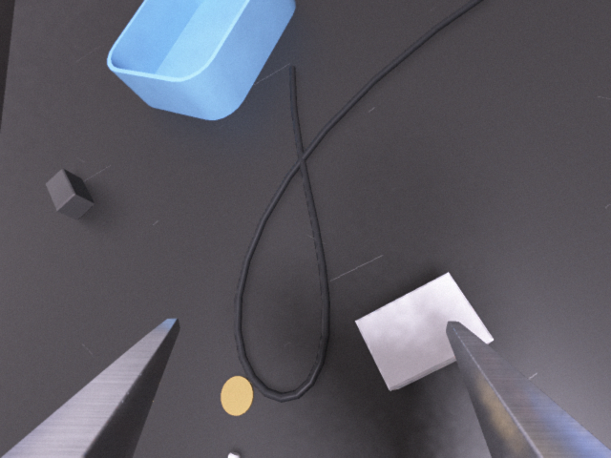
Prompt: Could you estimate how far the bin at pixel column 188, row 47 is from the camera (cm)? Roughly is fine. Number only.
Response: 42

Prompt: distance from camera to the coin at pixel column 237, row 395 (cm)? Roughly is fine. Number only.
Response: 25

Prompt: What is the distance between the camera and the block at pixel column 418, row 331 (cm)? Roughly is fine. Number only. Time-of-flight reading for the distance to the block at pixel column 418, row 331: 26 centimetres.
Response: 26

